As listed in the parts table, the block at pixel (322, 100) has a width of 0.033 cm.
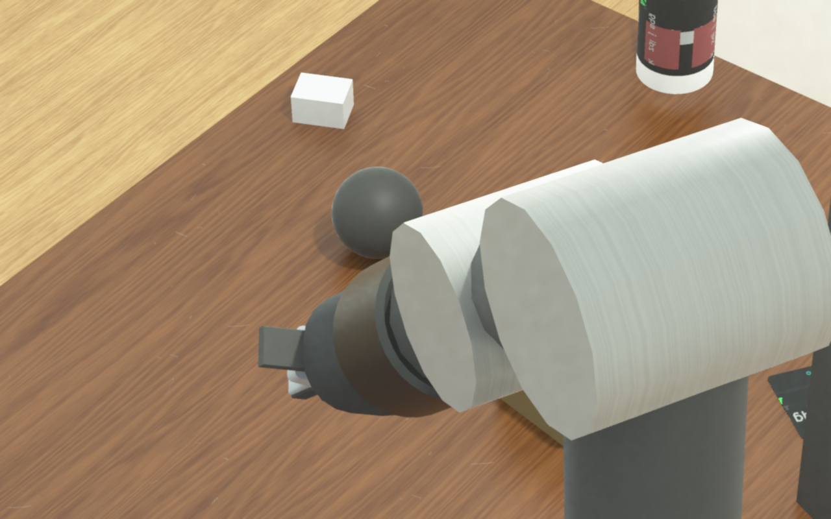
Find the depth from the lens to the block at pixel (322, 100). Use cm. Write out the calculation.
0.033 cm can't be right, so I'll go by the picture.
Actual size: about 4.2 cm
Edge pixels: (291, 96), (353, 104)
Size in pixels = sqrt((353 - 291)^2 + (104 - 96)^2) = 63 px
Focal length: about 2620 px
Distance = focal length * actual size / size in pixels = 2620 * 4.2 / 63 = 174.7 cm
